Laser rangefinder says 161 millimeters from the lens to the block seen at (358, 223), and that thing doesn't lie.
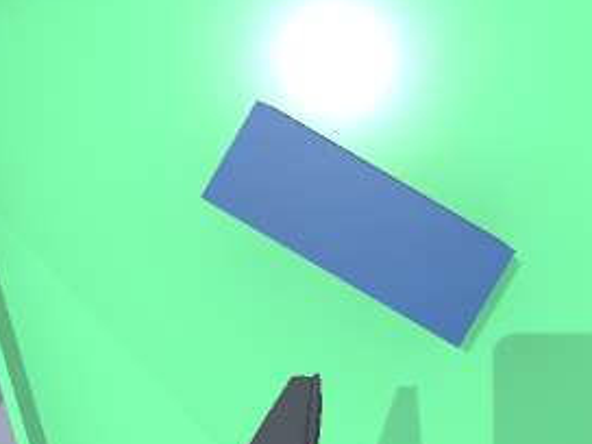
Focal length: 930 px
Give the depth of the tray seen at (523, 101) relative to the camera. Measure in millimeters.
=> 179 millimeters
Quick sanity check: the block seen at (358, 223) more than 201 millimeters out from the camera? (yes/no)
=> No
